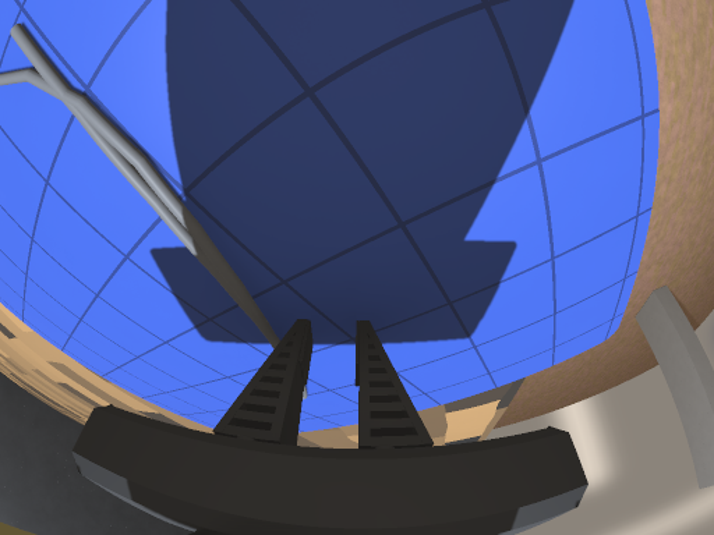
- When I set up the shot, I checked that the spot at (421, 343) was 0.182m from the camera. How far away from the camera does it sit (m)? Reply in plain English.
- No need to estimate: it's 0.182m.
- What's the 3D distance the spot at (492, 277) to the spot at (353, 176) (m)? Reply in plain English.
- 0.089m
